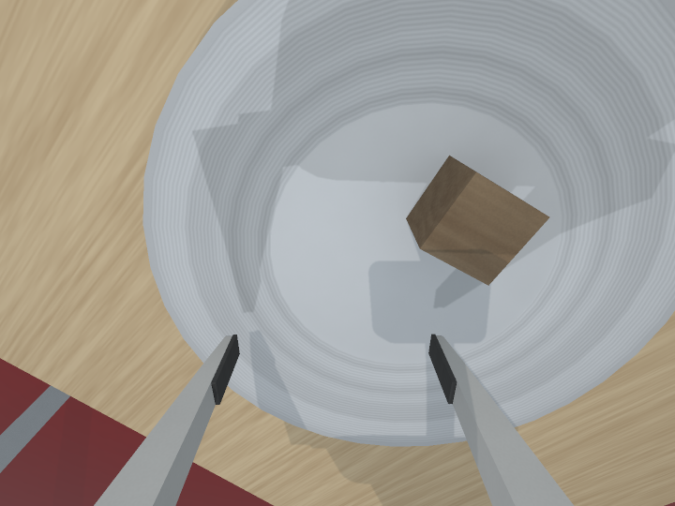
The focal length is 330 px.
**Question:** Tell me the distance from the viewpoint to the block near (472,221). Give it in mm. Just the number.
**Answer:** 121

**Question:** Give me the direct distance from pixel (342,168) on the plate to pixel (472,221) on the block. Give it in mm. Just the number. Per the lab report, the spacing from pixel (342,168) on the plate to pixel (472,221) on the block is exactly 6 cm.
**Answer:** 60

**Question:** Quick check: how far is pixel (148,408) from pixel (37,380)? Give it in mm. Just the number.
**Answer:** 1738

